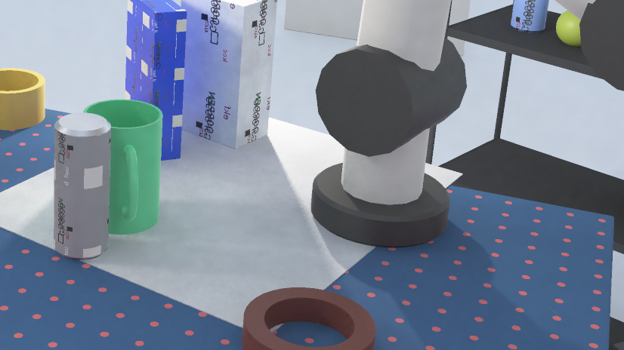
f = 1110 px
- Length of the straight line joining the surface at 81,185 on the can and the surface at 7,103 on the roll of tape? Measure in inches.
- 13.5 inches.
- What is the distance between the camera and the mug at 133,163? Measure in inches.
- 41.7 inches.
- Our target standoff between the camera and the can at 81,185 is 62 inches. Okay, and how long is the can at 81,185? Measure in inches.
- 5.5 inches.
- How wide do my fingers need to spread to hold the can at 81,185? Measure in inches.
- 2 inches.
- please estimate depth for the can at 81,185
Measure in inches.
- 40.6 inches.
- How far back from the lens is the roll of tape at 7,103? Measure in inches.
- 53 inches.
